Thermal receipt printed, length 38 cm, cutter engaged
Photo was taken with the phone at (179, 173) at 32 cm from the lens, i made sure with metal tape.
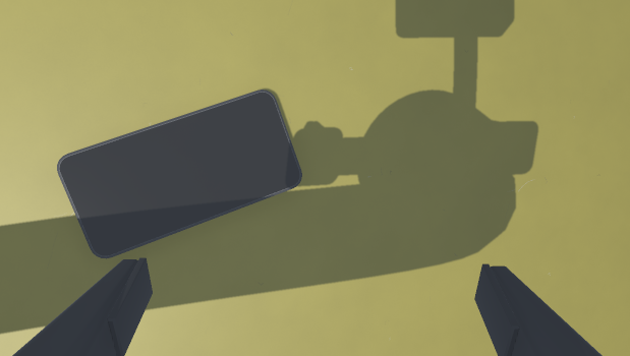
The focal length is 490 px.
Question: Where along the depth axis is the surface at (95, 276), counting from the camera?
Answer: 31.6 cm

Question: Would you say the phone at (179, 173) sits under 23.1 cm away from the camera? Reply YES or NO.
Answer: NO

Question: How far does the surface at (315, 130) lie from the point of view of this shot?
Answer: 35 cm

